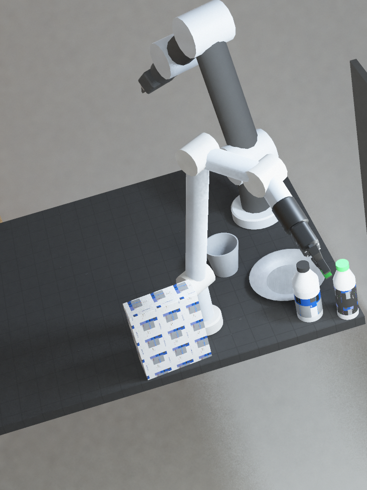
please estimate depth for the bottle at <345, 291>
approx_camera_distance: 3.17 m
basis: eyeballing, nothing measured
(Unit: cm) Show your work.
Real size: about 4.9 cm
Endpoints: (334, 290), (356, 288)
Apparent size = sqrt((356 - 334)^2 + (290 - 288)^2) = 22 px
Focal length: about 1050 px
Depth = focal length * real size / apparent size = 1050 * 4.9 / 22 = 233.9 cm
